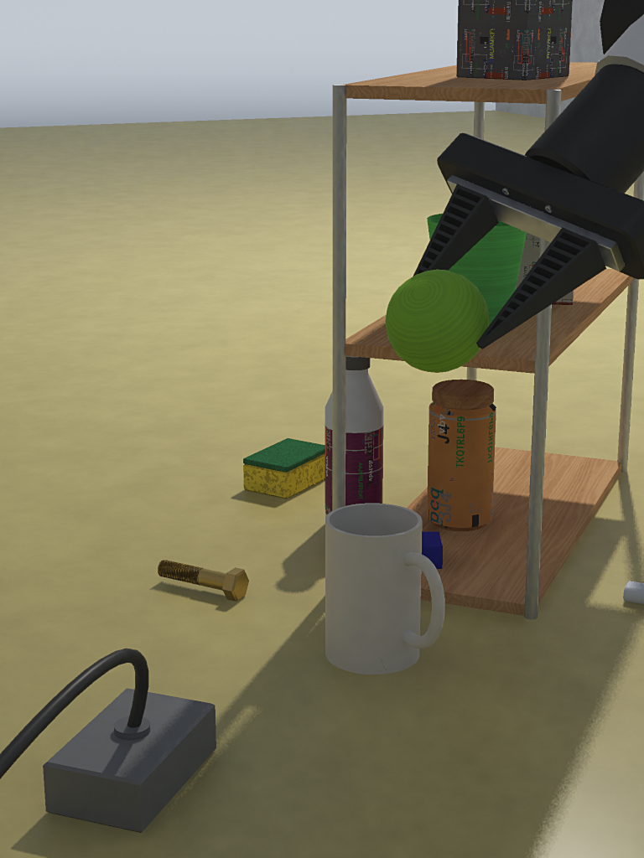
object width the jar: 6 centimetres
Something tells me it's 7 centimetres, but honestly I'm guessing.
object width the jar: 6 centimetres
